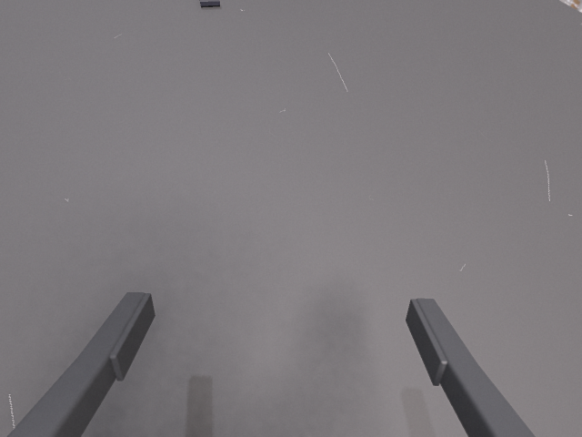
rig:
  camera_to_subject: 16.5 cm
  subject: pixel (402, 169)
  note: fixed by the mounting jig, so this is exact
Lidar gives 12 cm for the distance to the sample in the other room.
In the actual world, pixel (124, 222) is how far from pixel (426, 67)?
17.9 cm
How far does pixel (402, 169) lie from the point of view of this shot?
16.5 cm
